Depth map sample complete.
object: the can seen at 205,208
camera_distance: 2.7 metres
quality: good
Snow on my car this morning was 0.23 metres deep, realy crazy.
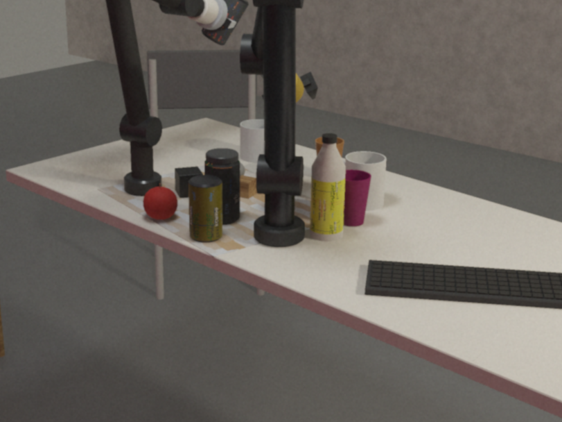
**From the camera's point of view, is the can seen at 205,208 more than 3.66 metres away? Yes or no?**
no

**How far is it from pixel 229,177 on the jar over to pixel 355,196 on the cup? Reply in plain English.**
I get 0.35 metres.

